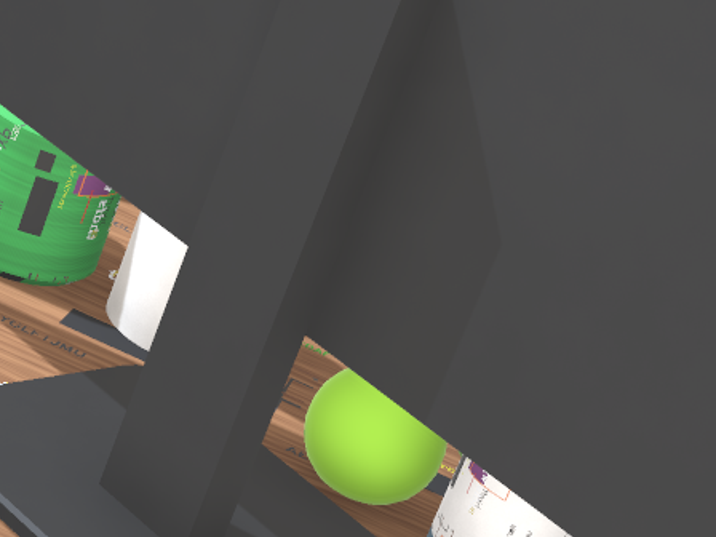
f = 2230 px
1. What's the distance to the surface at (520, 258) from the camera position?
34.1 inches.
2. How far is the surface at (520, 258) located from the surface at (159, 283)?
12.2 inches.
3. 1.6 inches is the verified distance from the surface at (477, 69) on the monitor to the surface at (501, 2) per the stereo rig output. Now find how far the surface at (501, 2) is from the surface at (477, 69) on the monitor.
1.6 inches.
